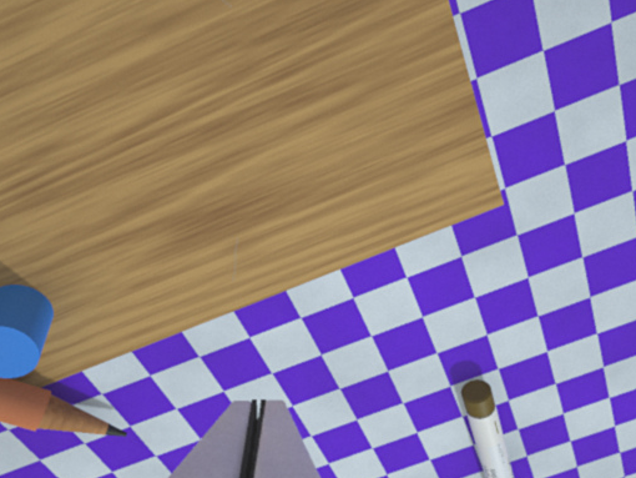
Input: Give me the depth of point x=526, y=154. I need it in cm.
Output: 25 centimeters
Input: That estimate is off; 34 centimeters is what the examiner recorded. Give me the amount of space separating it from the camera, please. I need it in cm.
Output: 34 centimeters
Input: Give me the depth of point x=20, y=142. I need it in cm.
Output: 30.4 centimeters
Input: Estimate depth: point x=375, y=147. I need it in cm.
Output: 32.7 centimeters
